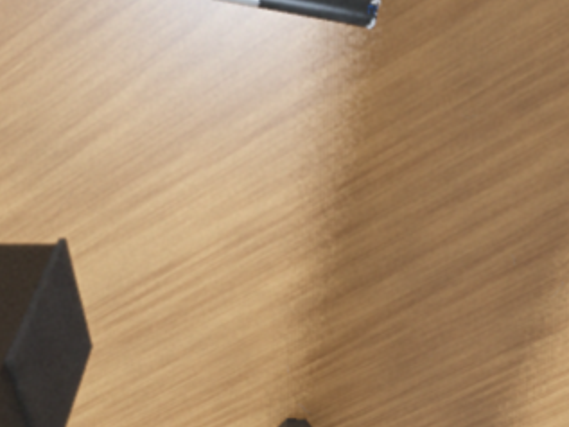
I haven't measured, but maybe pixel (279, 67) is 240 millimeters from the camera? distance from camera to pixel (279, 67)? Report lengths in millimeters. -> 252 millimeters.
